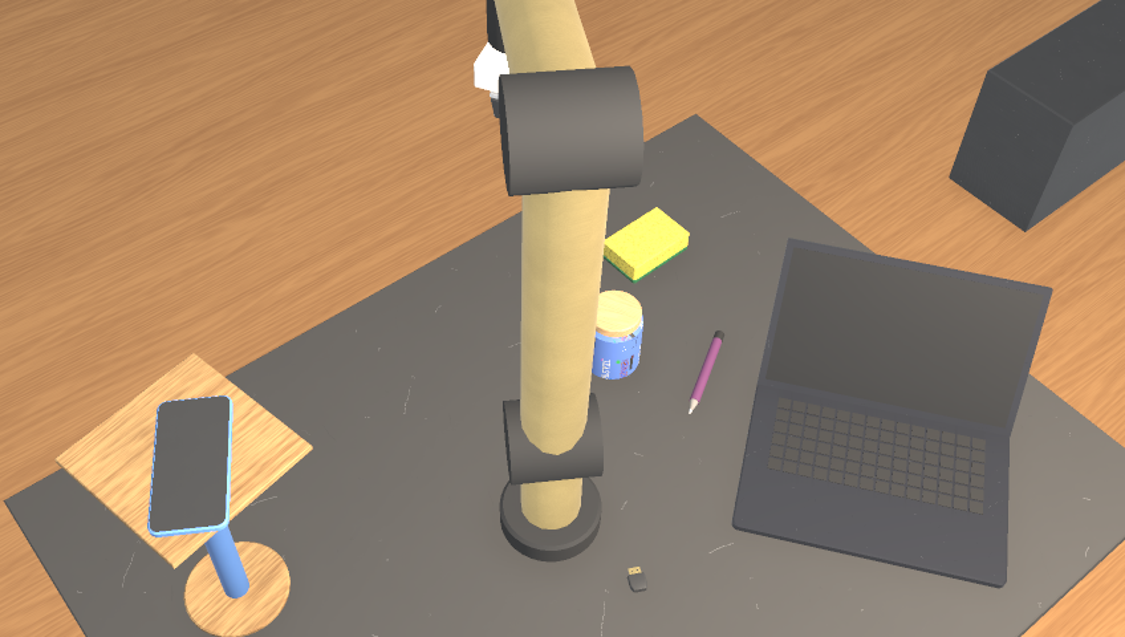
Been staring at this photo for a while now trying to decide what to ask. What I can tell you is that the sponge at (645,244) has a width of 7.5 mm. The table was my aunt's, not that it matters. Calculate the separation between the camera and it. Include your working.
7.5 mm can't be right, so I'll go by the picture.
Actual size ≈ 7.5 cm
Edges: (631, 223), (659, 265)
Size in pixels = √((659 - 631)² + (265 - 223)²) = 50 px
Focal length ≈ 1240 px
Depth = focal length × actual size / size in pixels = 1240 × 7.5 / 50 = 186.0 cm
